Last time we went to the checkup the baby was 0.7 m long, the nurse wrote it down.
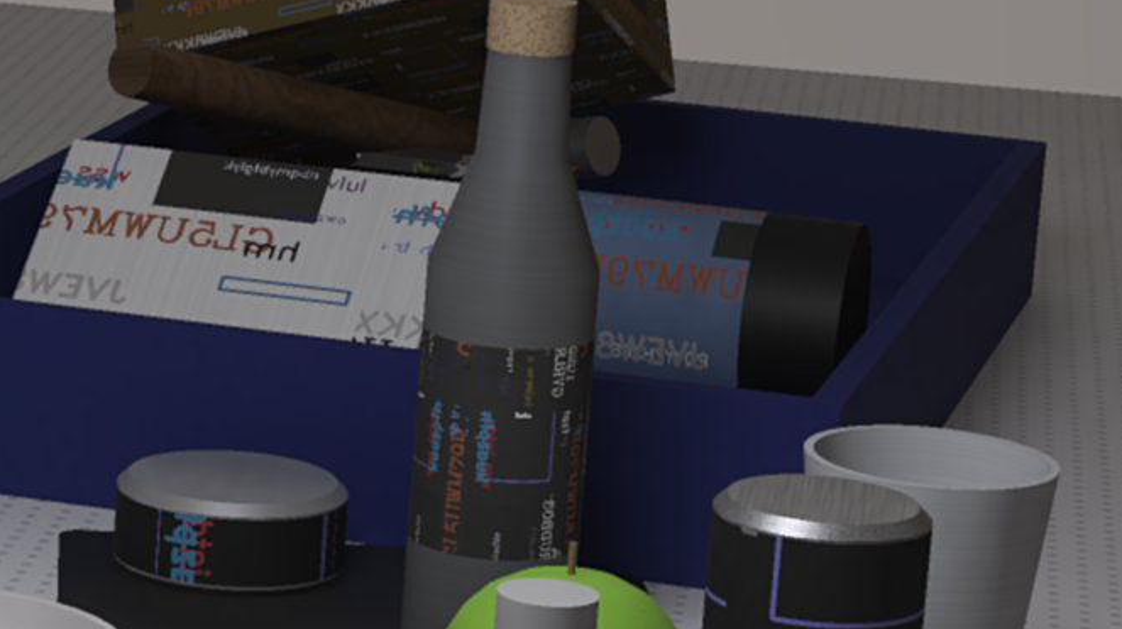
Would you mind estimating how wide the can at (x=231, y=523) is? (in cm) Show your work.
Depth ≈ 184.3 cm
Edges: (116, 516), (344, 531)
Apparent span = √((344 - 116)² + (531 - 516)²) = 228 px
Focal length ≈ 5080 px
Actual span = depth · apparent span / focal length = 184.3 · 228 / 5080 = 8.3 cm
